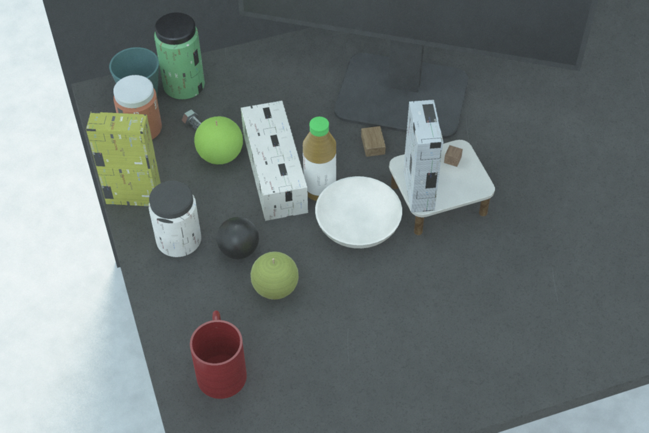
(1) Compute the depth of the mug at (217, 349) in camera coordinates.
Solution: It's about 1.57 m away.
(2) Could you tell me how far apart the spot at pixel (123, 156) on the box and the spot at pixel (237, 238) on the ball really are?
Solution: Straight line: 0.22 m.
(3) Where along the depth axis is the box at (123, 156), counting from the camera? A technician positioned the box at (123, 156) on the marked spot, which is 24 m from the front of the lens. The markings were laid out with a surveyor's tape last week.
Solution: It looks closer to 1.66 m, so I'd double-check that 24 m.
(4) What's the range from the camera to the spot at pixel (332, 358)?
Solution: Estimated at 1.59 m.
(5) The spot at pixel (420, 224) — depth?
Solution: Roughly 1.7 m.
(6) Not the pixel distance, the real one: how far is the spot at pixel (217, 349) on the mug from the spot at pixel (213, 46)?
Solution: Estimated: 0.86 m.
